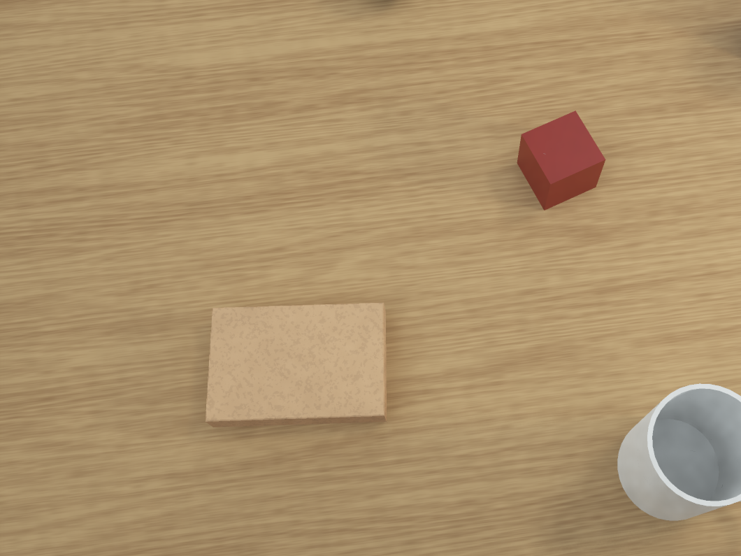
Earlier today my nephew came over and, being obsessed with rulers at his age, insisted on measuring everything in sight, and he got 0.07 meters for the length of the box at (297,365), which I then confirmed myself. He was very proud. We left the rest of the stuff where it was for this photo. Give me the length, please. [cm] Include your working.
True size = 7.0 cm (given)
So the length is 7.0 cm.
